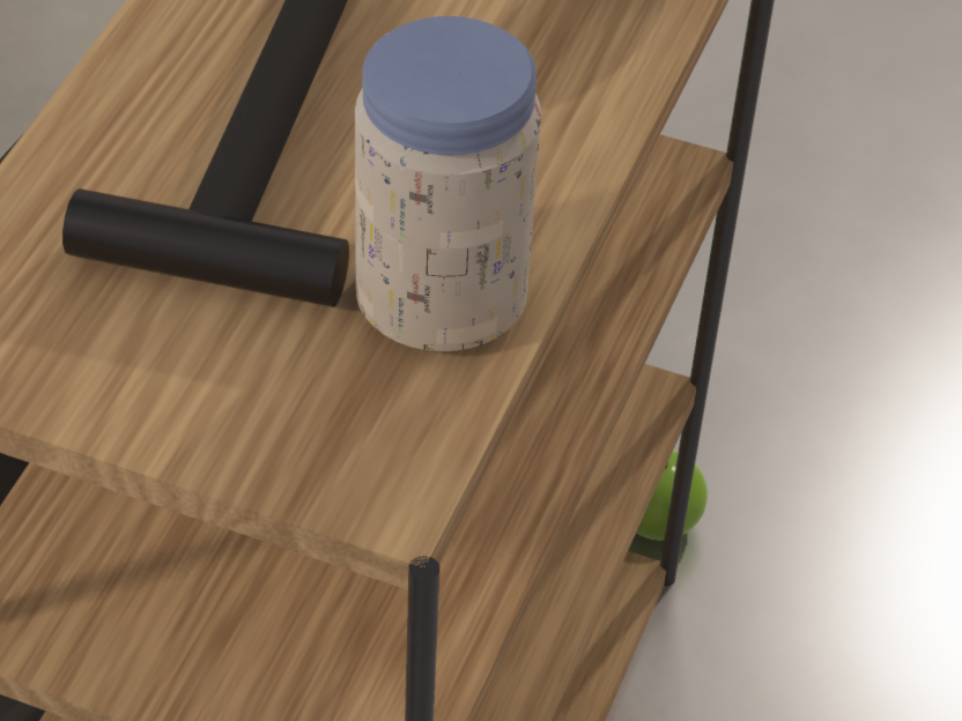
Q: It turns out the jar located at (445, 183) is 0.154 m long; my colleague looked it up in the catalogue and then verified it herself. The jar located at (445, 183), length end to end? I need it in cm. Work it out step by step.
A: Real size ≈ 15.4 cm (your figure)
There's nothing to calculate: the length is 15.4 cm.
